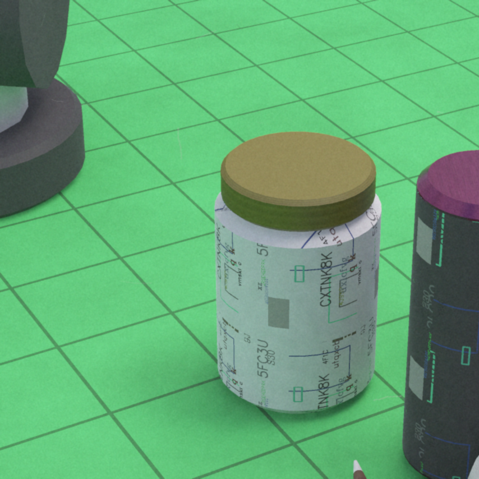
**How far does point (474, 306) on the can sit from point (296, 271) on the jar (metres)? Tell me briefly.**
Roughly 0.085 m in a straight line.

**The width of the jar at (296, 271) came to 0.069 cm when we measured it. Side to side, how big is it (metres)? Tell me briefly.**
Roughly 0.069 m. The 0.069 cm figure must have the wrong number or unit.

